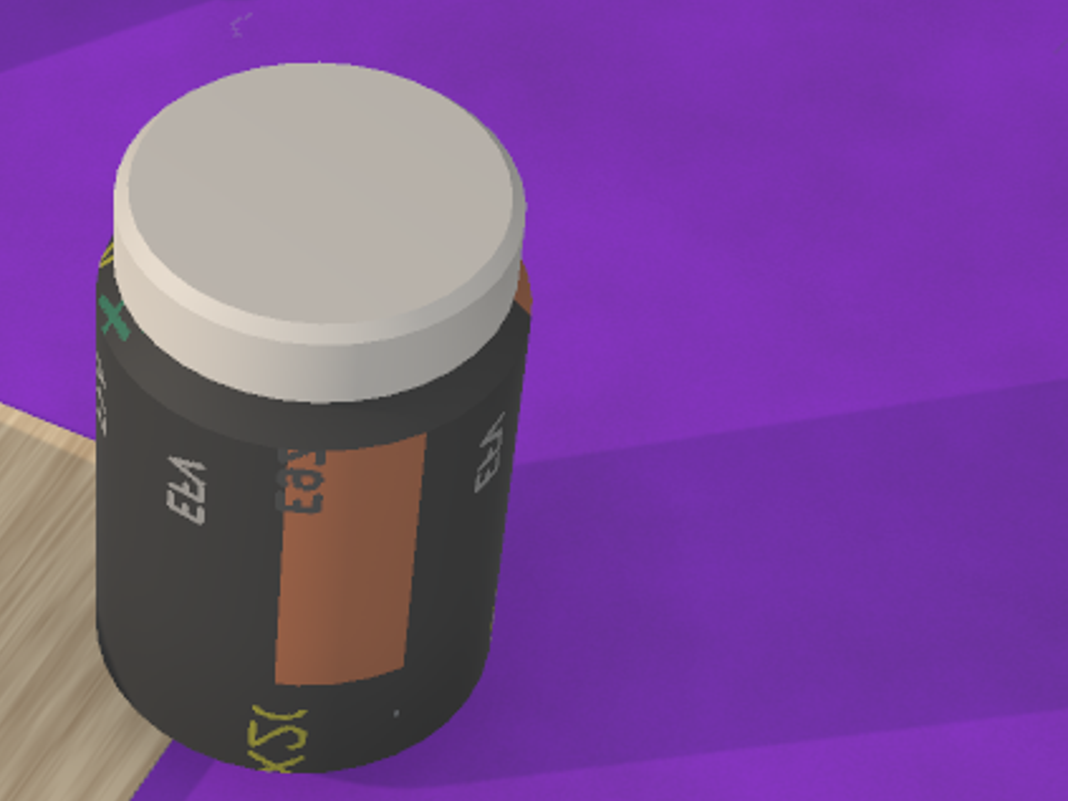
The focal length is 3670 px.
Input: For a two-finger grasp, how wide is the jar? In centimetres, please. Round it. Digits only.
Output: 6
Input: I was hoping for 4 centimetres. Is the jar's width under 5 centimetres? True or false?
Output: false
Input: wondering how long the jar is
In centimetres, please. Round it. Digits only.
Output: 11
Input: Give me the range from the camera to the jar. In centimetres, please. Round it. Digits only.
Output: 51
